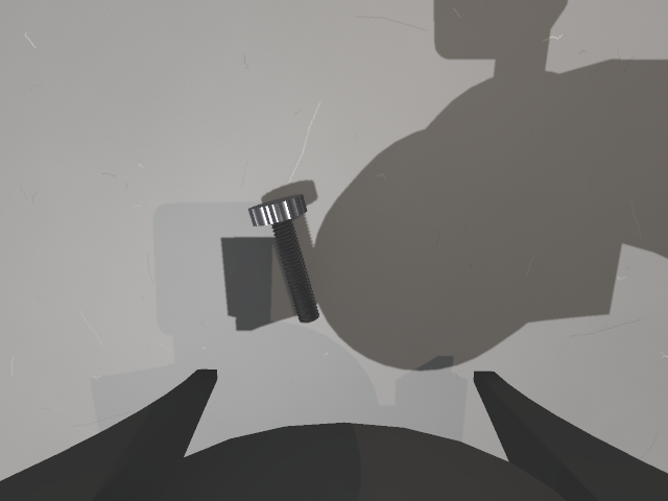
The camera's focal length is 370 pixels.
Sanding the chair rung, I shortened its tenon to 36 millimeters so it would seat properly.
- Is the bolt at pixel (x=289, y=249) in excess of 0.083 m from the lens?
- Yes
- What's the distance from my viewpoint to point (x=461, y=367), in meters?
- About 0.152 m.
